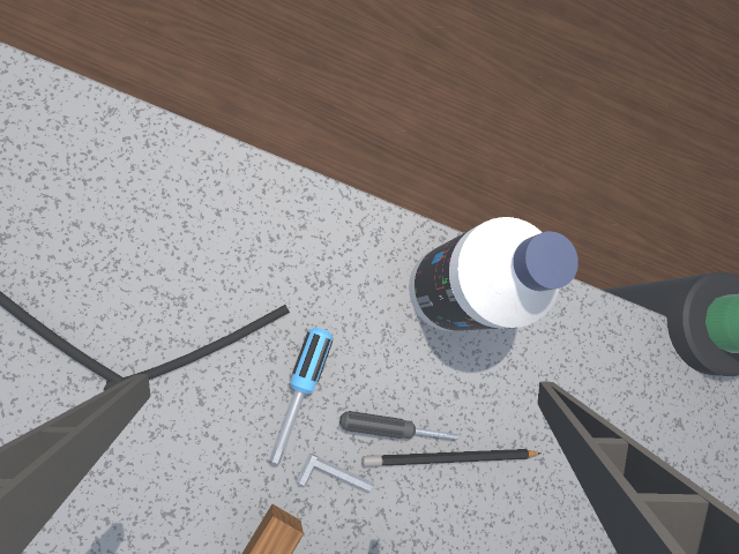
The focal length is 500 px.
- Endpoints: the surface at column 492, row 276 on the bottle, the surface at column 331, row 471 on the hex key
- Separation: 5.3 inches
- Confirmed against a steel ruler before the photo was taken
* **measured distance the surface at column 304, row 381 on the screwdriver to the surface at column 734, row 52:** 45.1 inches.
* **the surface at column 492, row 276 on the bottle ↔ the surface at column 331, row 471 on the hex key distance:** 5.3 inches.
